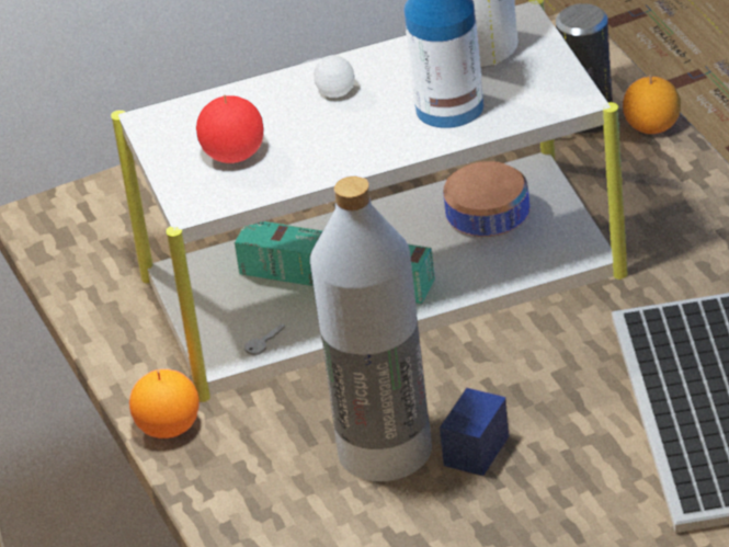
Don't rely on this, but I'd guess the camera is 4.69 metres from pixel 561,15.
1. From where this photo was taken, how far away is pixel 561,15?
~3.27 metres
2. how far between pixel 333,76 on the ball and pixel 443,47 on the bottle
~0.14 metres
